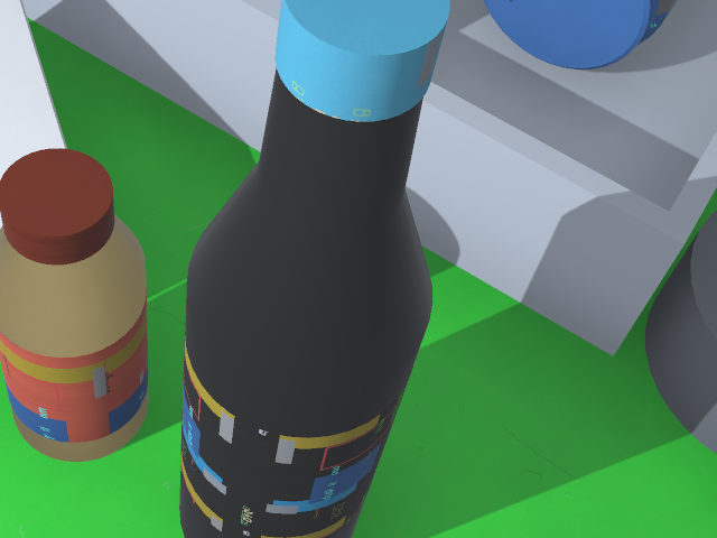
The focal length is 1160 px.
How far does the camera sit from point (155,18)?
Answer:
Point (155,18) sits about 46 cm away.
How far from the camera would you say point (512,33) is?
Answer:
Approximately 52 cm.
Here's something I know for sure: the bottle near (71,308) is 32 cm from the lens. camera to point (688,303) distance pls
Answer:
Depth: 41 cm.
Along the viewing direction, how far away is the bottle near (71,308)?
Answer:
It's 32 cm away.
